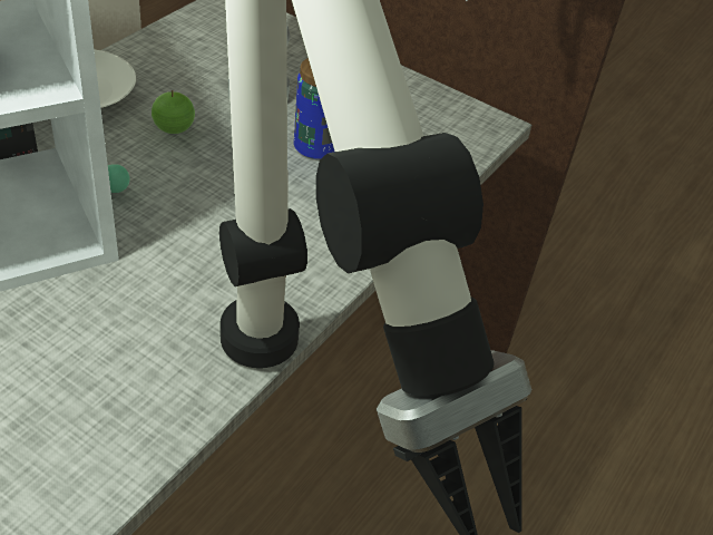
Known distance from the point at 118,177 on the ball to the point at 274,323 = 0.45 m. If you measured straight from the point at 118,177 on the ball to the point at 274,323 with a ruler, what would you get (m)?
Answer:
0.45
